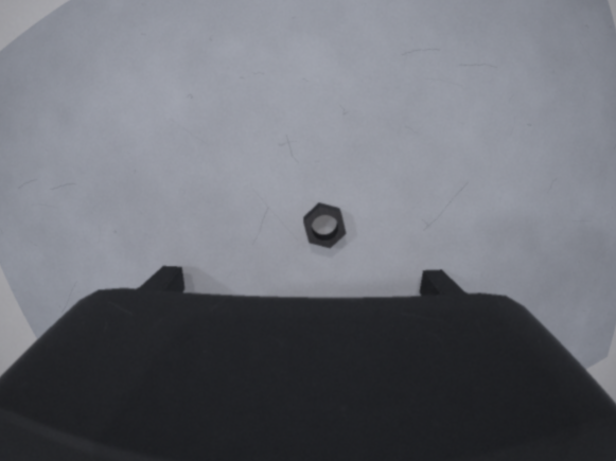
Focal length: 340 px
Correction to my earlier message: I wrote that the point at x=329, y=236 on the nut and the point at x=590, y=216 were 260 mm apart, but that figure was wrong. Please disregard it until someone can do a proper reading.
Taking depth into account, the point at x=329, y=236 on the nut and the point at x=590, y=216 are 152 mm apart.
